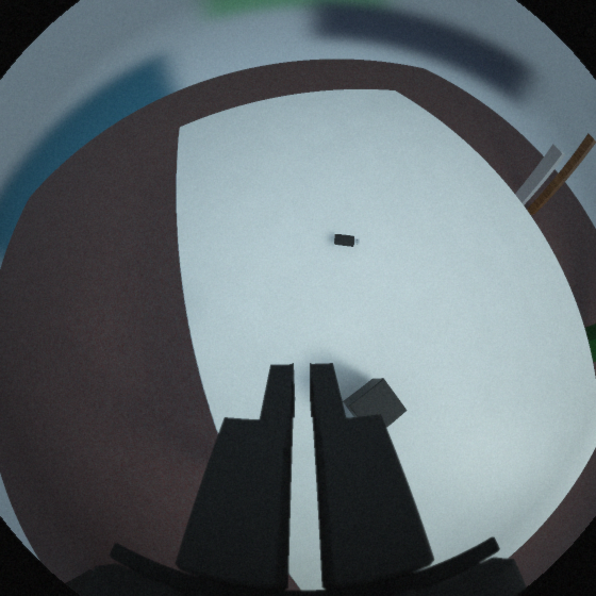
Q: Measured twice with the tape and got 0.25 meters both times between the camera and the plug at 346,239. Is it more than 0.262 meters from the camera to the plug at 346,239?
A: No
